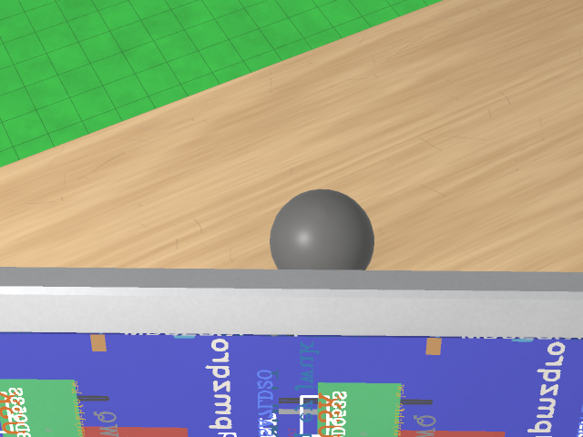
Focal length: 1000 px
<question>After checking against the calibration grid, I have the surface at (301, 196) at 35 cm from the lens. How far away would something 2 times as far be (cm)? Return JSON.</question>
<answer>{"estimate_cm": 70}</answer>
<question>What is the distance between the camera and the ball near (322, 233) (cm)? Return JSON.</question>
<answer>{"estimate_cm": 33.8}</answer>
